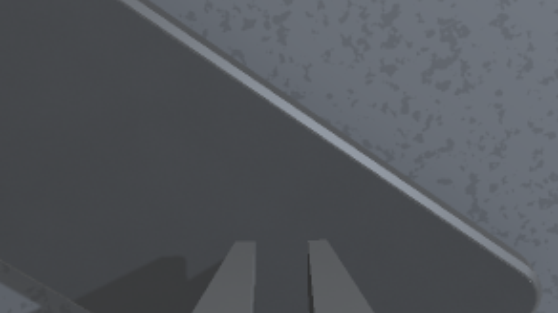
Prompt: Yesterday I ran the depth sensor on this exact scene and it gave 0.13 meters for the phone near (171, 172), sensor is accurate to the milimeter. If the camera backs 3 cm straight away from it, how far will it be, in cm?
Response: Going by the figure you gave, it's 16 cm.

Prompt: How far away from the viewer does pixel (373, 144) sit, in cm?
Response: The z-distance from the camera to pixel (373, 144) is 13.5 cm.

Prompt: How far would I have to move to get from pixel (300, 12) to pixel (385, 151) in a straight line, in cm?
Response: The distance from pixel (300, 12) to pixel (385, 151) is 3.2 cm.

